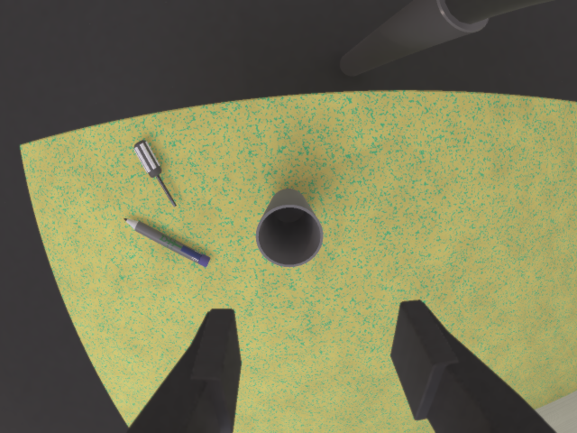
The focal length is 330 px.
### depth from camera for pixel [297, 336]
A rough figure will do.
Roughly 21 in

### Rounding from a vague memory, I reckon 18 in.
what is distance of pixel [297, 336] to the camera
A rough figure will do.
Roughly 21 in

